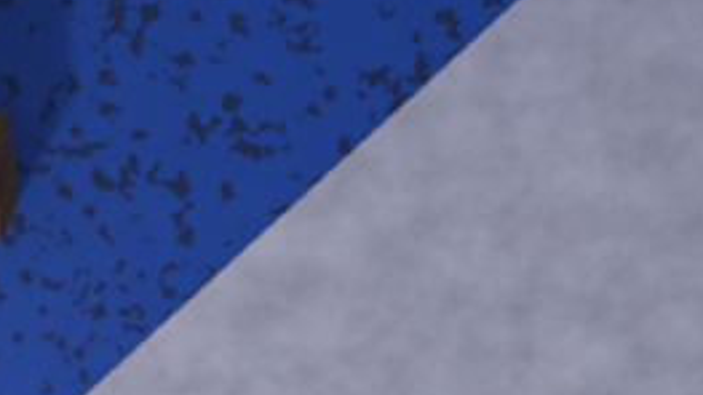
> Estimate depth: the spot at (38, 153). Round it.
about 43 centimeters
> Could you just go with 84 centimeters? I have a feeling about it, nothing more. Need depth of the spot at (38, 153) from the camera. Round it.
about 43 centimeters
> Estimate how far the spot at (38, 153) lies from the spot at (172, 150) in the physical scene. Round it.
about 5 centimeters
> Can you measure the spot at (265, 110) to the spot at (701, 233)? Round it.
about 98 centimeters
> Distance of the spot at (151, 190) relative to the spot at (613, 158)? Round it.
about 91 centimeters
